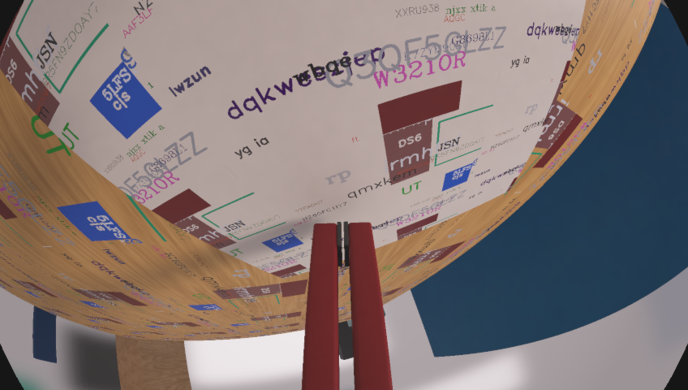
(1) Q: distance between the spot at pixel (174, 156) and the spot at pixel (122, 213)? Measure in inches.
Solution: Roughly 2 in.
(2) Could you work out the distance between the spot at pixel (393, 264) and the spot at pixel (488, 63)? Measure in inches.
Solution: 8.4 in or so.
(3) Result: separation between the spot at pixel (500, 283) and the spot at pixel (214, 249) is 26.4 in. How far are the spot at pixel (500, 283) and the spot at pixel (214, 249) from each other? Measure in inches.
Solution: It comes to 26.4 in.
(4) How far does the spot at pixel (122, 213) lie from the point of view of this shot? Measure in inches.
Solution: 2.8 in.
